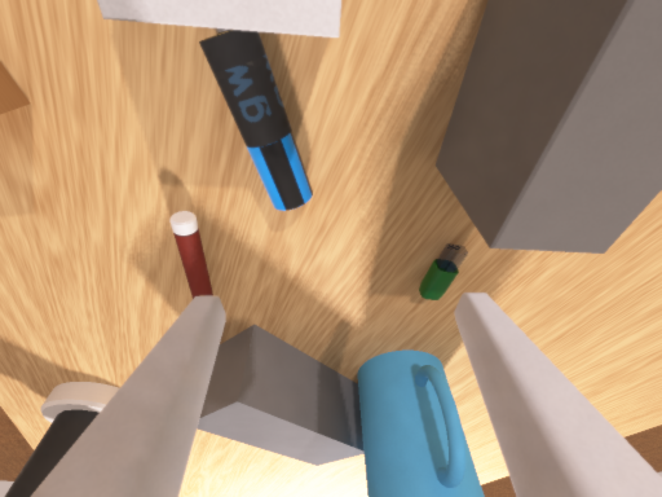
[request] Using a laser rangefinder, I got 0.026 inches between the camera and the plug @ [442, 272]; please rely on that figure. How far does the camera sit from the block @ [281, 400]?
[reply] 8.5 inches
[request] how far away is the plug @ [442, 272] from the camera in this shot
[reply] About 7.1 inches, going by the photo. Is 0.026 inches a typo?
